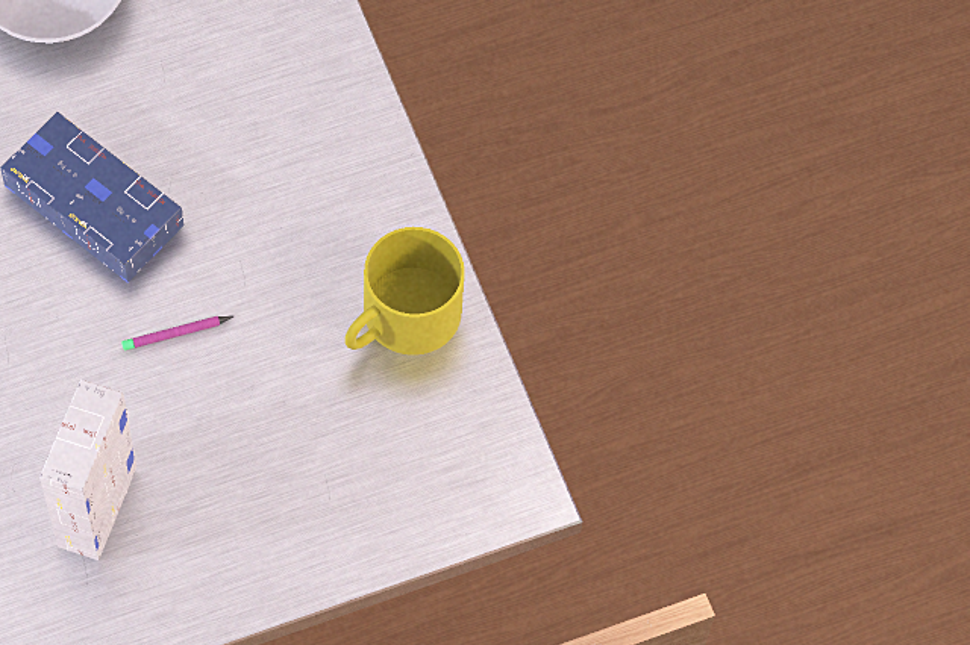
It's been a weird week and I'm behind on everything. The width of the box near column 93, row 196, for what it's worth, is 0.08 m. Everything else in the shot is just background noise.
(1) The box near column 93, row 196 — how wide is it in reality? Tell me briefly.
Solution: 0.08 m
